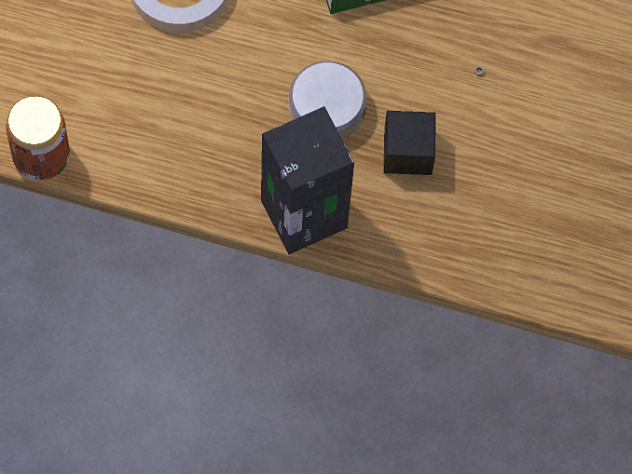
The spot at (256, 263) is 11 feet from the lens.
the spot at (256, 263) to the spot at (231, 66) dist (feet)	2
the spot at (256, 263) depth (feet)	11
